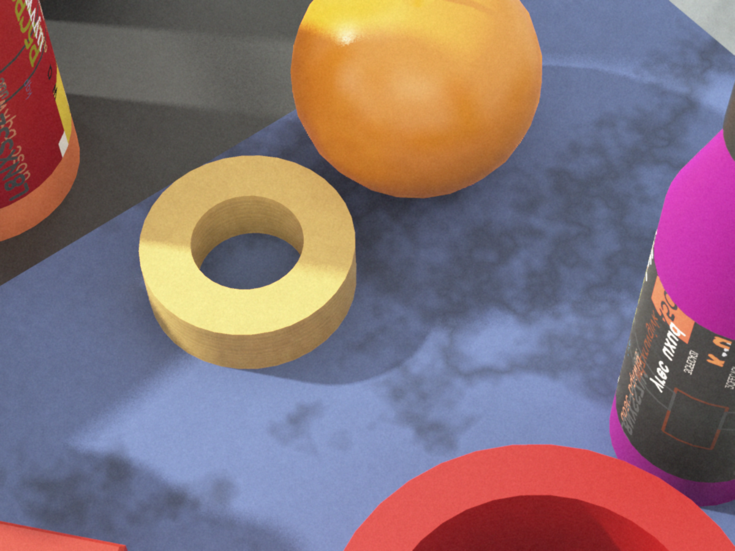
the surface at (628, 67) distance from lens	0.489 meters
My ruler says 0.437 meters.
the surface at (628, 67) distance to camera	0.437 meters
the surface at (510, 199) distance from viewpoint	0.412 meters
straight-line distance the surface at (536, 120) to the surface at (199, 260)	0.103 meters
